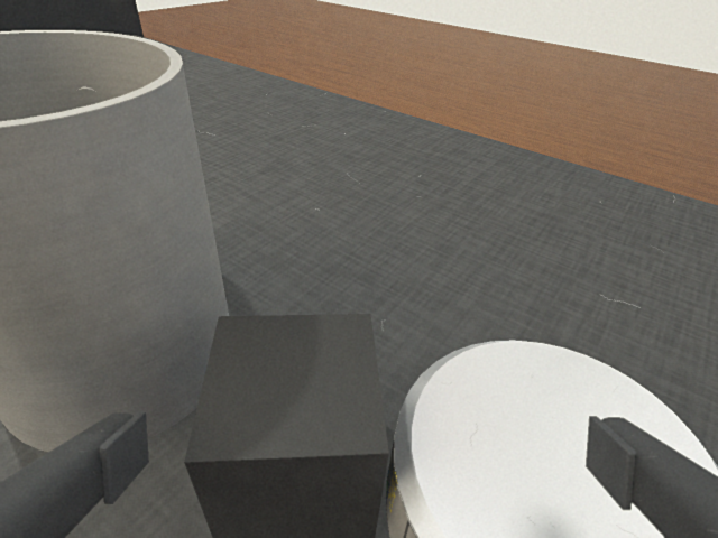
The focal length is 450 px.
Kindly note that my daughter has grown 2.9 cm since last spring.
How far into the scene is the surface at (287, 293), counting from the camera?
Approximately 21 cm.
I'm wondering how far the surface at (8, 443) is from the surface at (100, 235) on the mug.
Approximately 9.3 cm.
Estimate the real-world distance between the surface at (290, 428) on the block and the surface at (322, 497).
Approximately 2.2 cm.
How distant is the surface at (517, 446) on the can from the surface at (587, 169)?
Approximately 27.2 cm.
